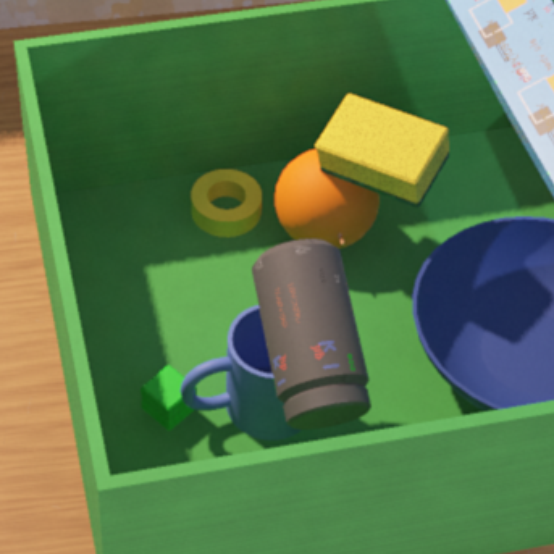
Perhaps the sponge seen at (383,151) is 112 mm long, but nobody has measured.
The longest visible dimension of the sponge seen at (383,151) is 90 mm.
